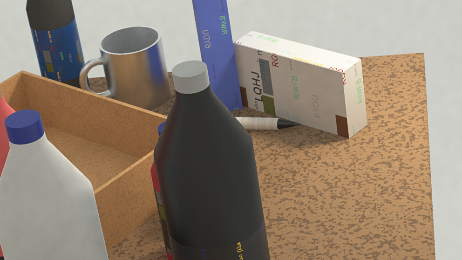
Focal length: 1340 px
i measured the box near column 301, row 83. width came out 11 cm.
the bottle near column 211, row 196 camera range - 127.2 cm
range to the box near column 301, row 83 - 178.6 cm
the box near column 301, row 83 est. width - 11 cm
